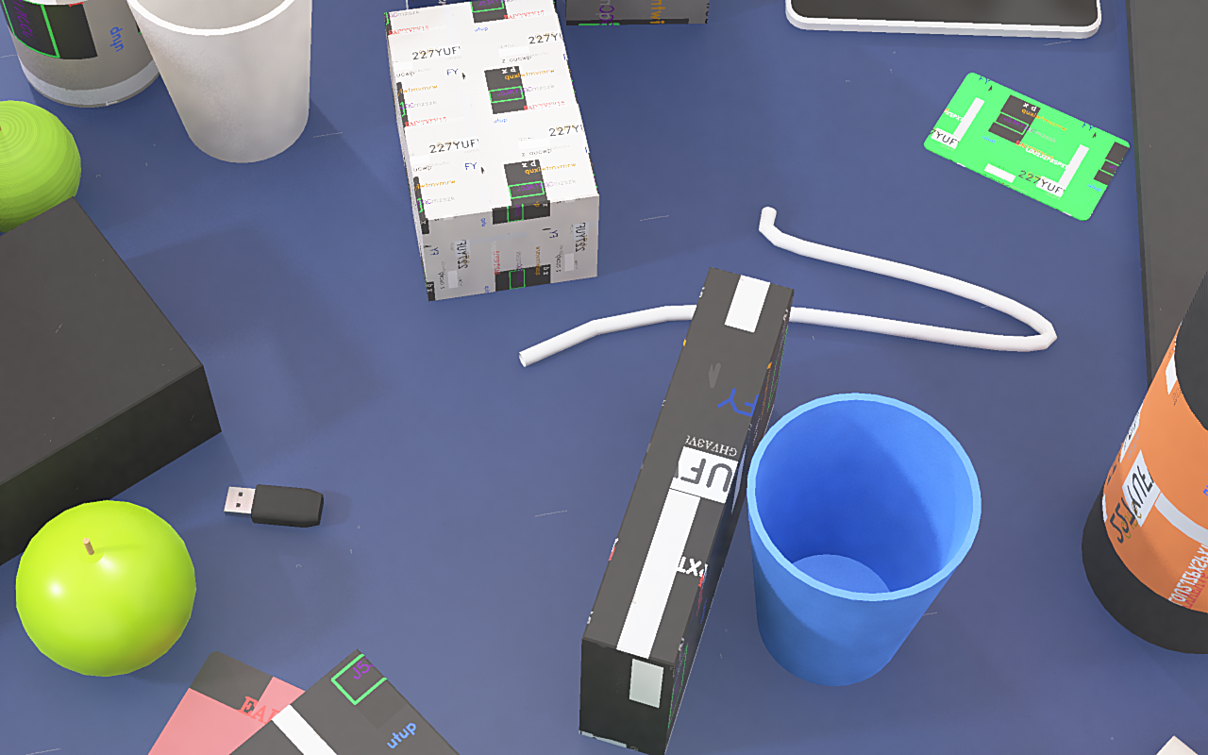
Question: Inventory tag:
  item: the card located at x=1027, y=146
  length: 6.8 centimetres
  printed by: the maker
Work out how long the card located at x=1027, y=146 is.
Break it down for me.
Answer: True size = 6.8 cm, as given
There's nothing to calculate: the length is 6.8 cm.
